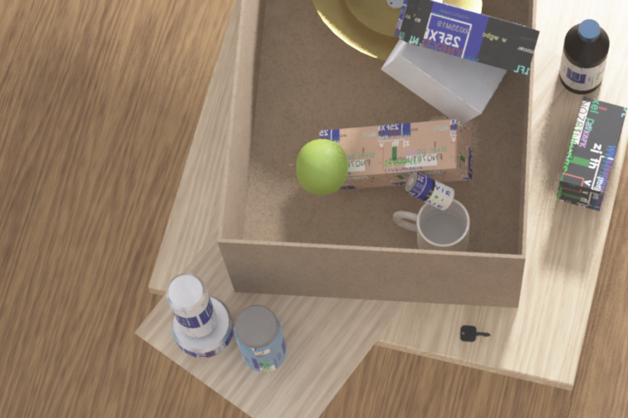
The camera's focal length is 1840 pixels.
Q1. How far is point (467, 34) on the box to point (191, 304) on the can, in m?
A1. 0.51

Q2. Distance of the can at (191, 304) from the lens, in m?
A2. 2.42

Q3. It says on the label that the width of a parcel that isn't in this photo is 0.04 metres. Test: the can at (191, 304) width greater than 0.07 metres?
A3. No.

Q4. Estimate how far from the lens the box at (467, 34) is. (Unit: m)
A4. 2.42

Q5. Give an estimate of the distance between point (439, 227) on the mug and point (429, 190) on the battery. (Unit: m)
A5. 0.12

